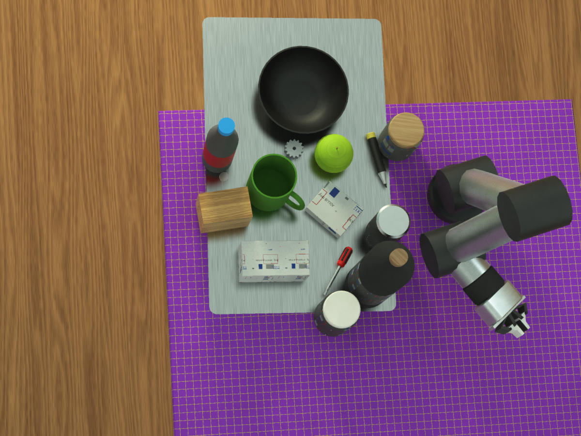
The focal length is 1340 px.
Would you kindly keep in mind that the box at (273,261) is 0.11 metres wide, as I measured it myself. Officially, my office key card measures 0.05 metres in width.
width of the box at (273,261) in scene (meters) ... 0.11
